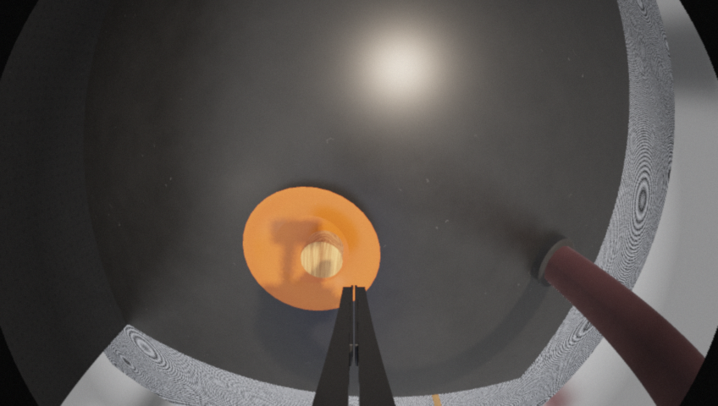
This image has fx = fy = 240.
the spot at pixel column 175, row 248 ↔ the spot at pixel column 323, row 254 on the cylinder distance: 24.4cm
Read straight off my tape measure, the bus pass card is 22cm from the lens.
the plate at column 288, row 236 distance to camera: 27cm
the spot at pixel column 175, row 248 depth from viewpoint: 27.9cm
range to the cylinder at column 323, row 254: 24.3cm
